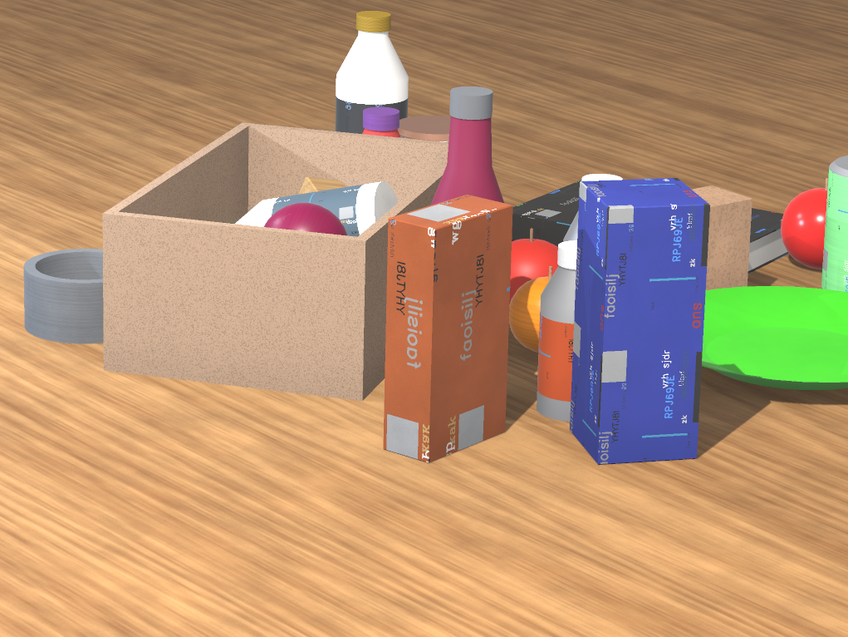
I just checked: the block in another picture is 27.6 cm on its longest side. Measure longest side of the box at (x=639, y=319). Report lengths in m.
0.19 m end to end.
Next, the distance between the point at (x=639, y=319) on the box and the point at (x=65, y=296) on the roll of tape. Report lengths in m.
roughly 0.48 m
